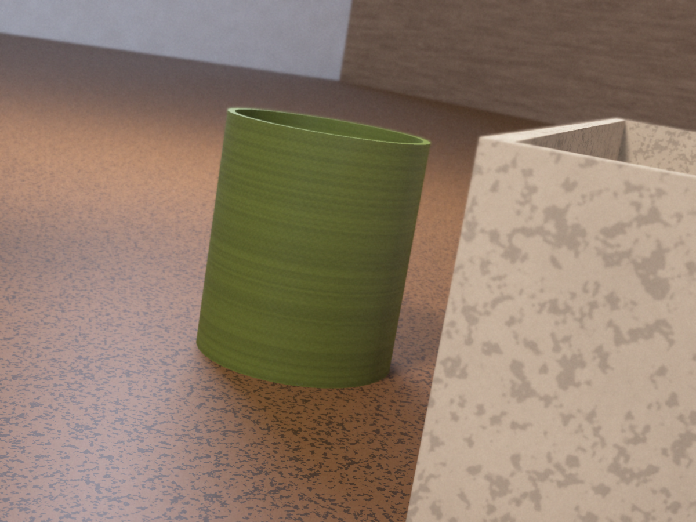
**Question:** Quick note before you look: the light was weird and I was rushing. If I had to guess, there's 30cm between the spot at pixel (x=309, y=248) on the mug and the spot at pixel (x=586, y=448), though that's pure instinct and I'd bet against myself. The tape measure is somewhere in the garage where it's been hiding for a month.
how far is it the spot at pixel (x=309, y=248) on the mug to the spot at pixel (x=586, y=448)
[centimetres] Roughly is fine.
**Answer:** 21cm

